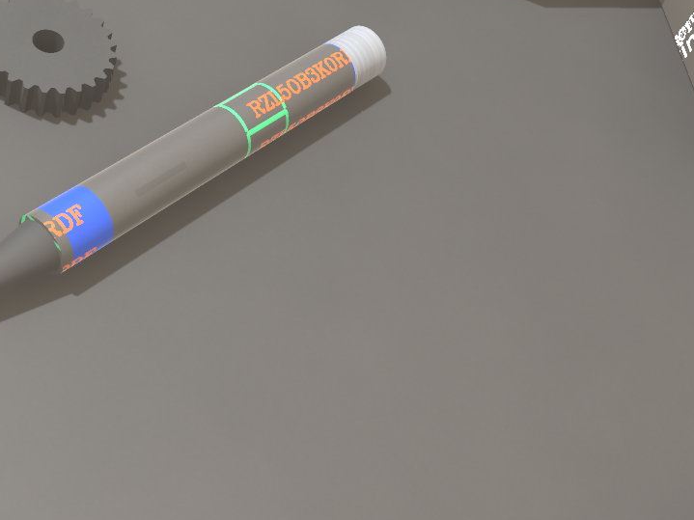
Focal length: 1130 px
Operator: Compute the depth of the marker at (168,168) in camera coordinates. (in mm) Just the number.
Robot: 226
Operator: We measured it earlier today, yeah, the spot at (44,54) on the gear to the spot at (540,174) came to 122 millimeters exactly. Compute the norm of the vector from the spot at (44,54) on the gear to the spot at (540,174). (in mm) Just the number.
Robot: 122
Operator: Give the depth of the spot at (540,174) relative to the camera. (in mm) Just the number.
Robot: 281
